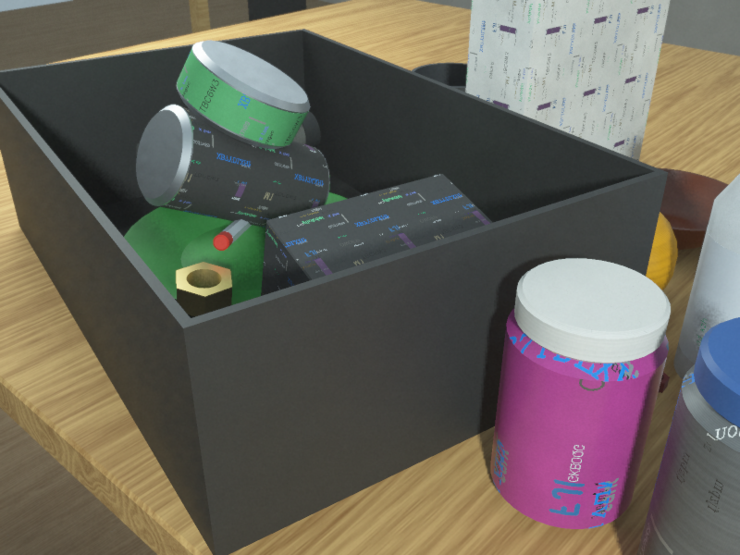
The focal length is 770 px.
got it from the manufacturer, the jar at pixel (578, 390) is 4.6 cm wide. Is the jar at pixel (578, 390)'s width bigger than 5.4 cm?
no

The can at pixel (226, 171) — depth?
36 cm

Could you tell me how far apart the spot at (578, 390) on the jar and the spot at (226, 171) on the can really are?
20.6 cm

